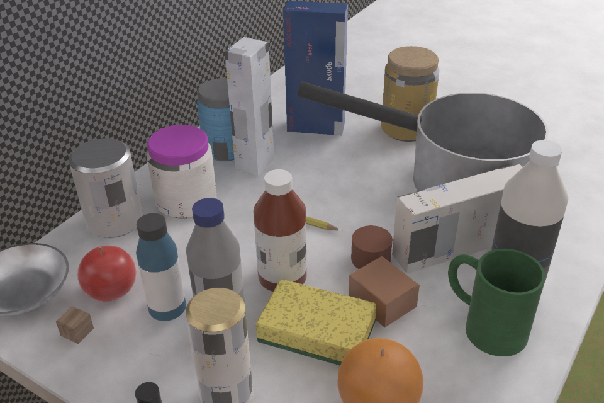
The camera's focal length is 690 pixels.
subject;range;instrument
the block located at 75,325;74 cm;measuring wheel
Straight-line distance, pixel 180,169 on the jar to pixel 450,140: 40.4 cm.
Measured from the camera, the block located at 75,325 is 74 cm away.
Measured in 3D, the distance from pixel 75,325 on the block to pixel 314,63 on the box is 49.6 cm.
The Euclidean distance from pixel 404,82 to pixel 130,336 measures 51.5 cm.
